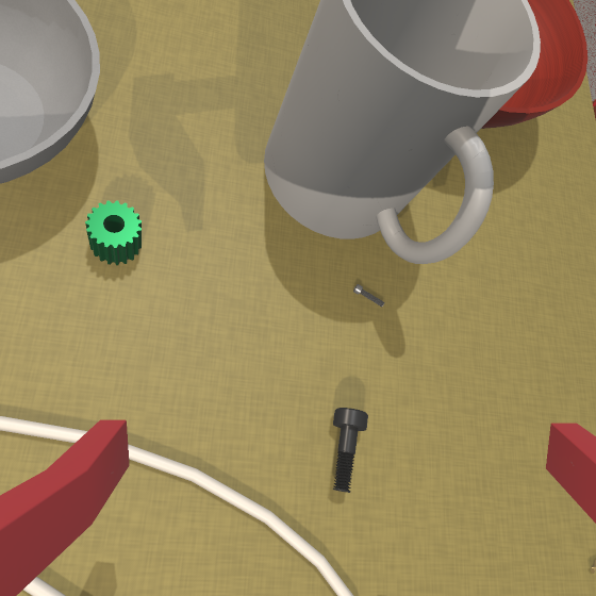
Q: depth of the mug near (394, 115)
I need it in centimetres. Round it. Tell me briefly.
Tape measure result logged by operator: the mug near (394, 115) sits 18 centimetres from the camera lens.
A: 18 centimetres.
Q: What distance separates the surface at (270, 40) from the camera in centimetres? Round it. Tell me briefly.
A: 30 centimetres from the camera.
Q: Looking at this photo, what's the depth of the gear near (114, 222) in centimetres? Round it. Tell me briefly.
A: It's 22 centimetres away.
